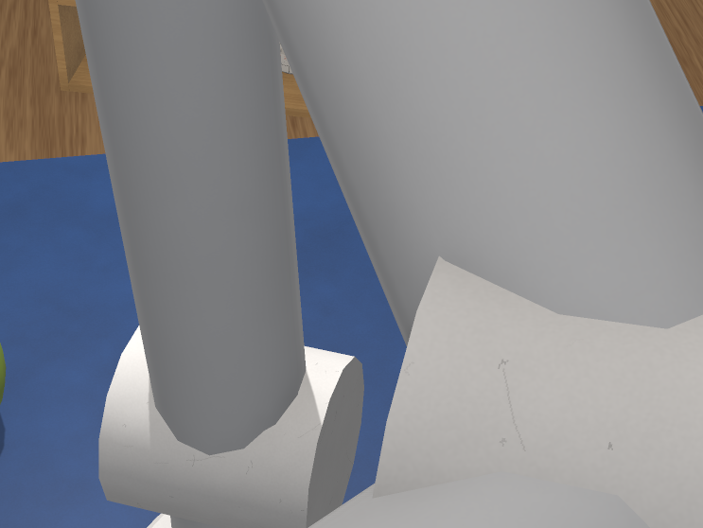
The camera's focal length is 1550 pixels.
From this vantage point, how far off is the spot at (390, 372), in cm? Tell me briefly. Around 73.3 cm.
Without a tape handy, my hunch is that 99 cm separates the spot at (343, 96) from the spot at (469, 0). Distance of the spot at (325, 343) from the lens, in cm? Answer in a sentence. It's roughly 74.8 cm from the lens.
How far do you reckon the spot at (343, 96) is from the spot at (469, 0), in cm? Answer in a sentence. My estimate is 2.3 cm.
